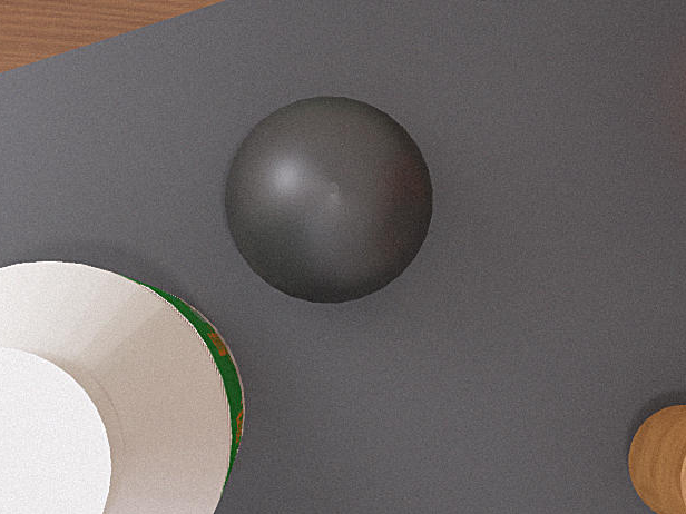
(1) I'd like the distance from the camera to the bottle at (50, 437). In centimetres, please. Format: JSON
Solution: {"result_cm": 15.5}
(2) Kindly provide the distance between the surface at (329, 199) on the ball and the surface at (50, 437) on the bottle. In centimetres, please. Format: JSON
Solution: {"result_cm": 9.4}
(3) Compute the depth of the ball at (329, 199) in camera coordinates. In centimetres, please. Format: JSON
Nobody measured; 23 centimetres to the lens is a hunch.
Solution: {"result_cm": 23.7}
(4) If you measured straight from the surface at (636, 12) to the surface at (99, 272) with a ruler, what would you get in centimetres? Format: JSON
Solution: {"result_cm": 15.2}
